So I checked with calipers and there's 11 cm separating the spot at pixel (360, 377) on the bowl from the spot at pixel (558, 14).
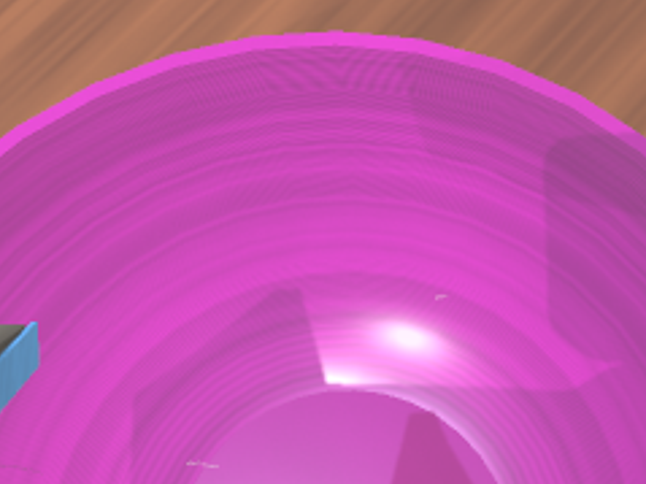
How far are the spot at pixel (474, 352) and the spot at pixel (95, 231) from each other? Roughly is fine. 9 cm
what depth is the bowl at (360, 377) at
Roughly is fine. 29 cm
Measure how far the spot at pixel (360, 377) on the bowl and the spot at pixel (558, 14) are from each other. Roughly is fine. 11 cm
